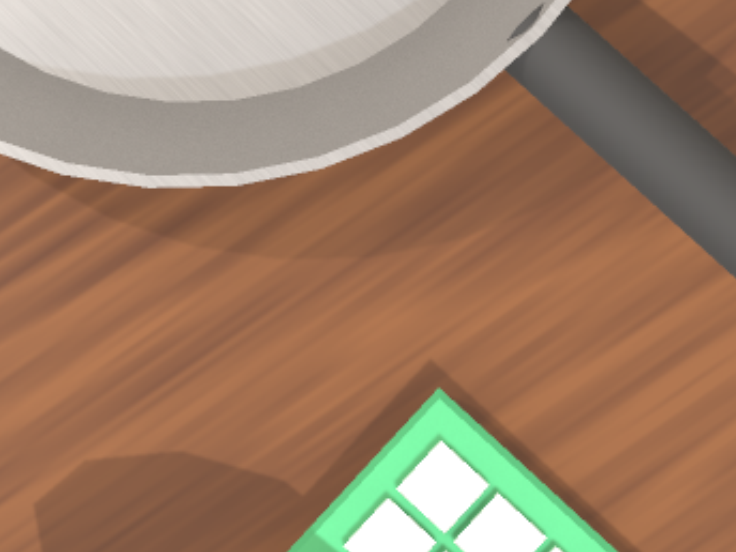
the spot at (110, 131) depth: 1.21 m
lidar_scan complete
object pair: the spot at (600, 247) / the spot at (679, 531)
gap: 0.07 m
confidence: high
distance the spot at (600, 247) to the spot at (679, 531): 0.07 m
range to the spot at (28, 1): 1.18 m
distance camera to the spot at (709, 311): 1.17 m
